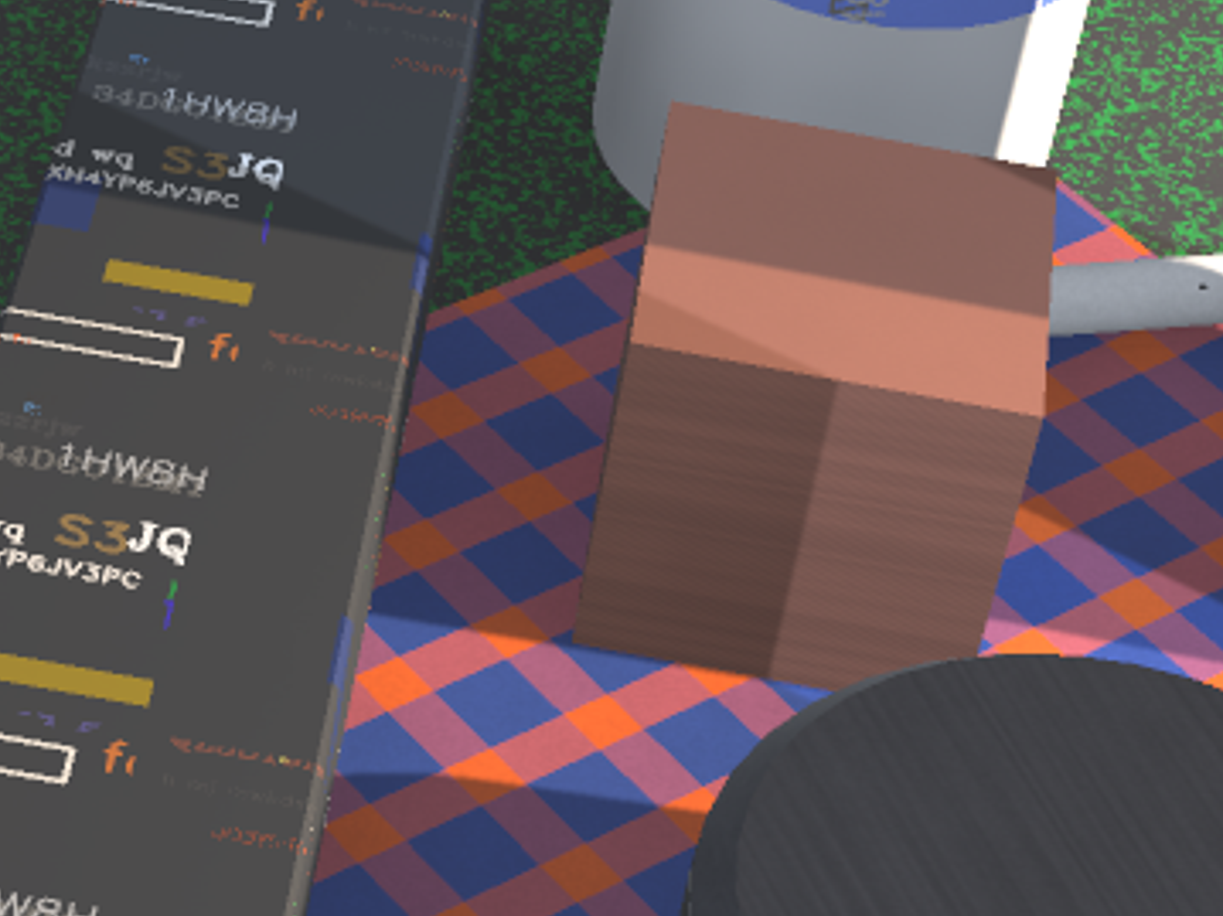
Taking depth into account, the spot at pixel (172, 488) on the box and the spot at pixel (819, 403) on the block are 7.3 centimeters apart.
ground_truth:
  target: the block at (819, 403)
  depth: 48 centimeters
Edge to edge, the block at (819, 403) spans 4.4 centimeters.
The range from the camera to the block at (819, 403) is 48 centimeters.
